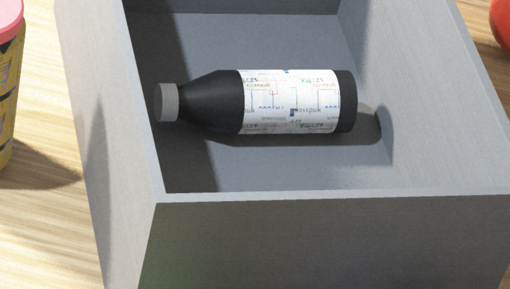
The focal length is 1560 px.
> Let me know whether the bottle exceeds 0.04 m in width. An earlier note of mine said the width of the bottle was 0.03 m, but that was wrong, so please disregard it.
yes
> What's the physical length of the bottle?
0.16 m
